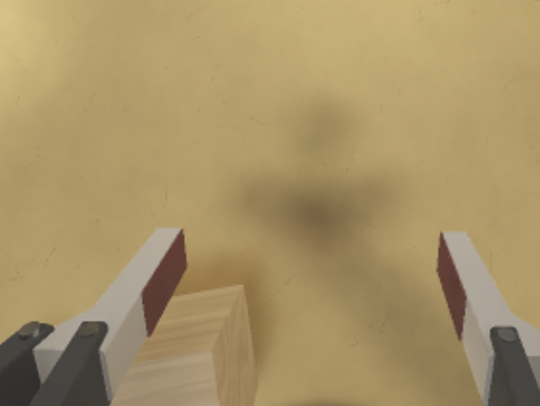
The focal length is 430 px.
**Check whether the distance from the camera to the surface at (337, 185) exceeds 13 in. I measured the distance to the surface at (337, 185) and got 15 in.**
Yep

